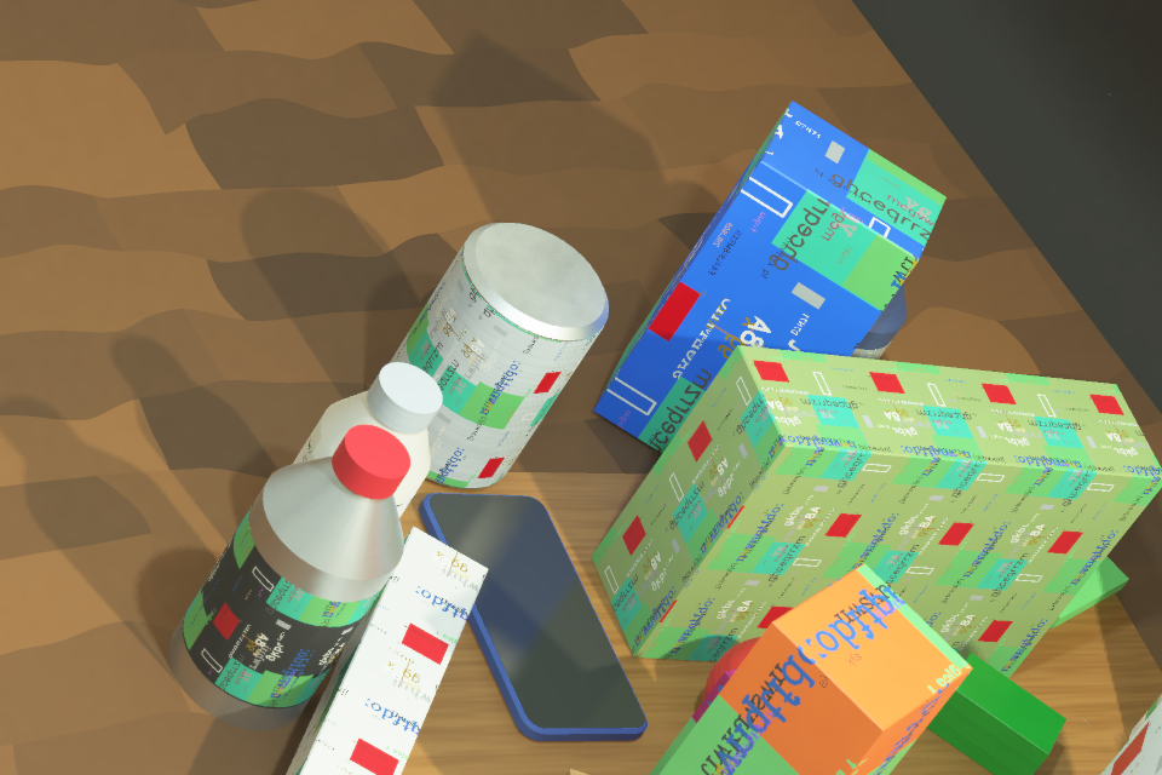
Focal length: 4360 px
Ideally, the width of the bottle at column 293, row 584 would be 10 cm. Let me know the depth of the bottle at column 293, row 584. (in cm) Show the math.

True size ~ 6.3 cm
Edges: (236, 532), (364, 614)
Size in pixels = sqrt((364 - 236)**2 + (614 - 532)**2) = 152 px
Distance = focal length * true size / size in pixels = 4360 * 6.3 / 152 = 180.7 cm
